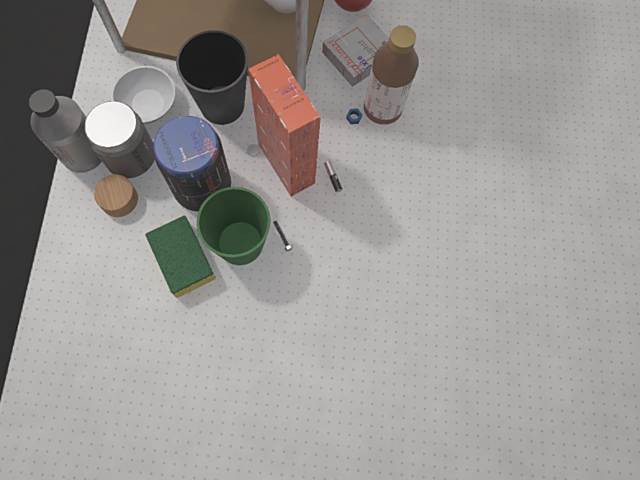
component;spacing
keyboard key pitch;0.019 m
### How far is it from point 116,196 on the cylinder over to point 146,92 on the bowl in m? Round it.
Approx. 0.17 m.

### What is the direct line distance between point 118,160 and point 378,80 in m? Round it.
Approx. 0.34 m.

